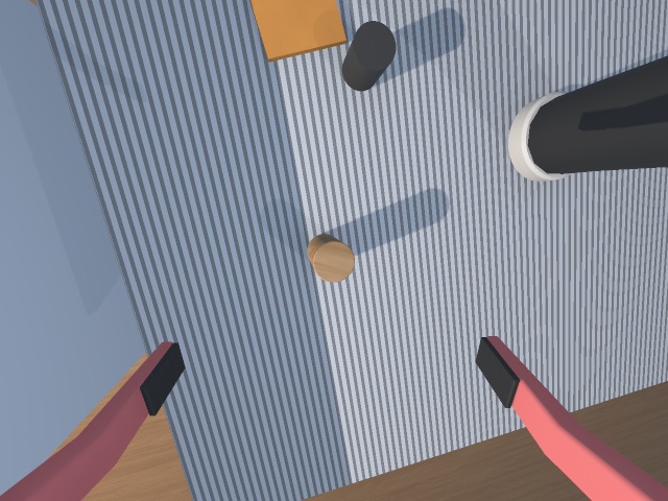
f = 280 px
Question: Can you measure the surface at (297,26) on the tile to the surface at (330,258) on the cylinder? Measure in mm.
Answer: 206

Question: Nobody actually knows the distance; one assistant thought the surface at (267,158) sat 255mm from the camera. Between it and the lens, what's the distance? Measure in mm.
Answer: 264

